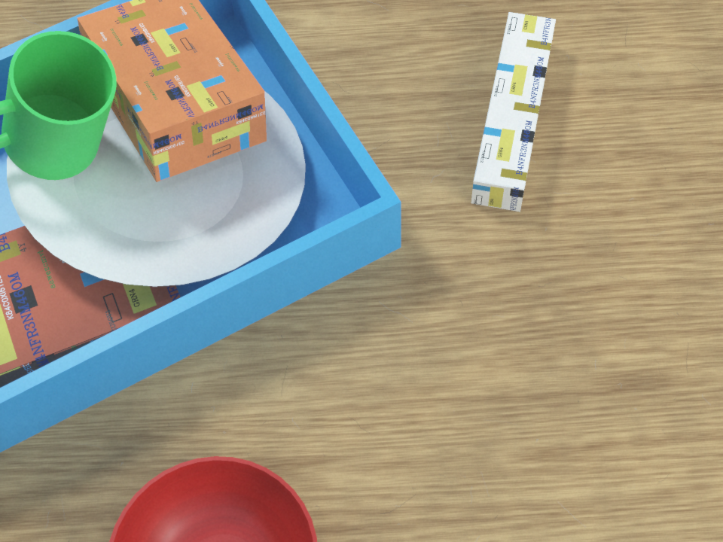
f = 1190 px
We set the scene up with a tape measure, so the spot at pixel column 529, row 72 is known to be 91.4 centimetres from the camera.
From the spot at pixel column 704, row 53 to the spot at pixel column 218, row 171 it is 40.1 centimetres.
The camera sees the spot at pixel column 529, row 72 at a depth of 91.4 centimetres.
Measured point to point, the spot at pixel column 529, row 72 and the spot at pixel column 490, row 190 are 10.5 centimetres apart.
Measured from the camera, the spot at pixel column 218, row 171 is 90.1 centimetres away.
